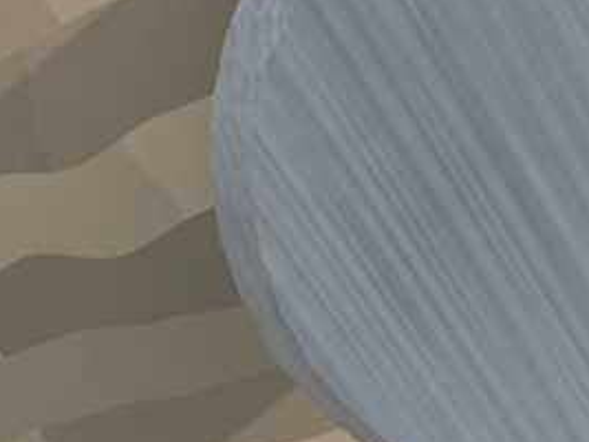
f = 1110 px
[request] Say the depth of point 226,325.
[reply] approximately 8.8 in
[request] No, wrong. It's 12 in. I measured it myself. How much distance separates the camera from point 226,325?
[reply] 12 in
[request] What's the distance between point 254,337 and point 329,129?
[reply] approximately 7.4 in
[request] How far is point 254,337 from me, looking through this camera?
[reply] approximately 12 in
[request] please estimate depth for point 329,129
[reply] approximately 4.9 in
